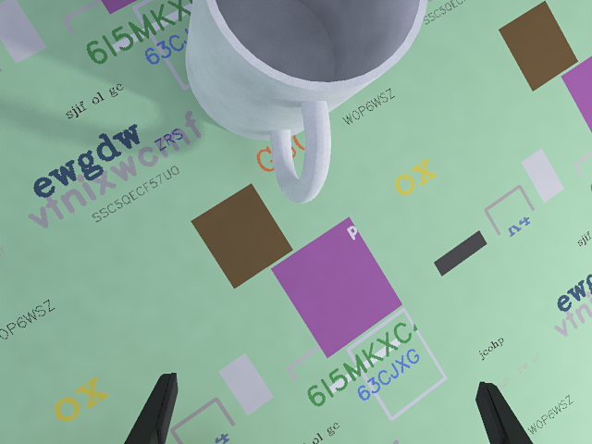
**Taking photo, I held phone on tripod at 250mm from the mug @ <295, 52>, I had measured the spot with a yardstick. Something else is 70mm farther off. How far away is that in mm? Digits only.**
320

